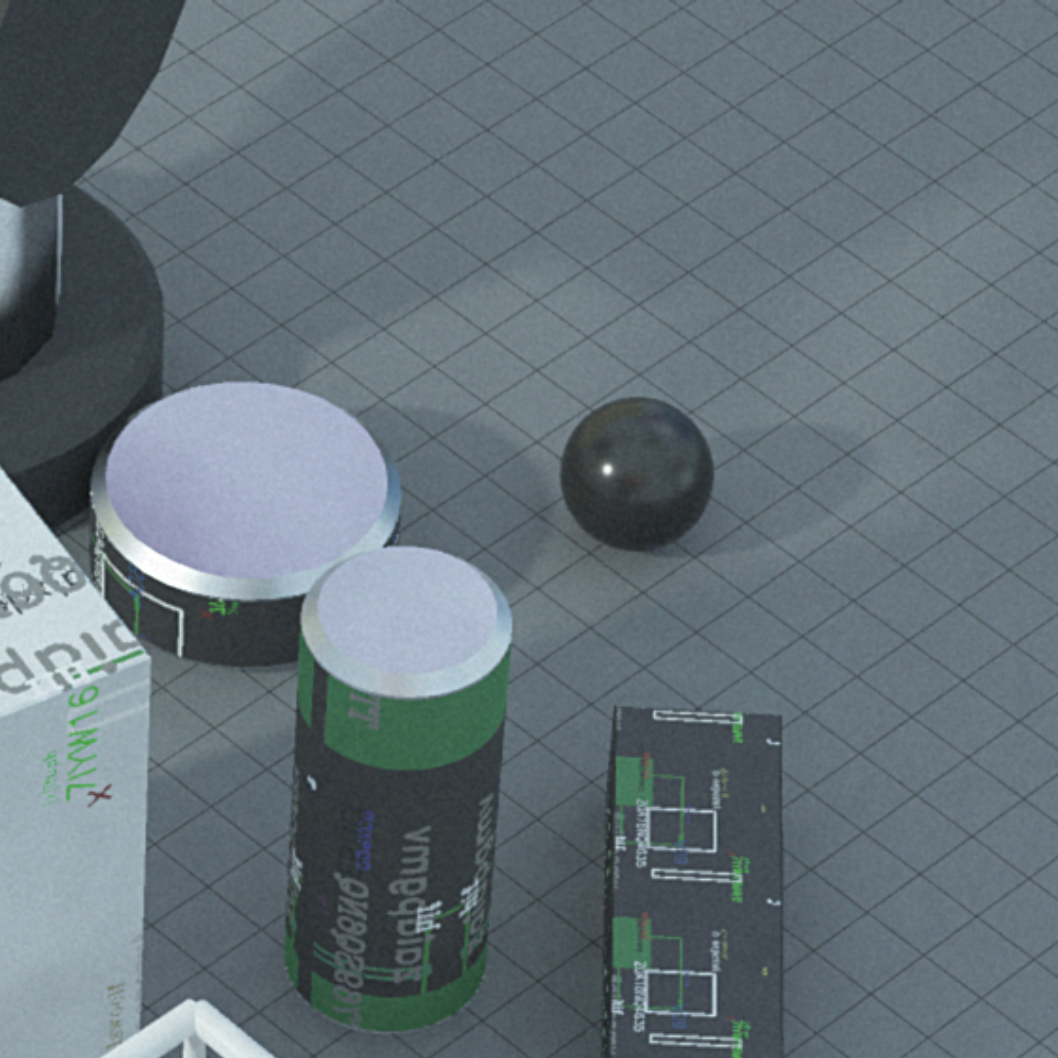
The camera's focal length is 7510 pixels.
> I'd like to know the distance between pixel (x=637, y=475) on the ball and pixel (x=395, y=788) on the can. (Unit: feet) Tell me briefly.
About 0.7 ft apart.
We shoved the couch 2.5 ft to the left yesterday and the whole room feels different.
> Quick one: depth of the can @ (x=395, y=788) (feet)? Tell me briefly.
Roughly 6.2 ft.
